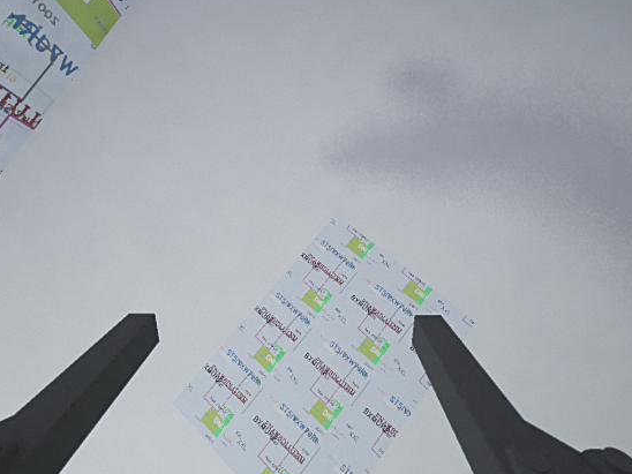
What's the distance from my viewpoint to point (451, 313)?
I'd estimate 14 inches.

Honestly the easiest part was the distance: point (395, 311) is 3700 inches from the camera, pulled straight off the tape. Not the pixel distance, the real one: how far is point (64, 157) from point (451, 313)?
Estimated: 23 inches.

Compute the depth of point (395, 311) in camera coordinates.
Roughly 15 inches. The 3700 inches figure must have the wrong number or unit.

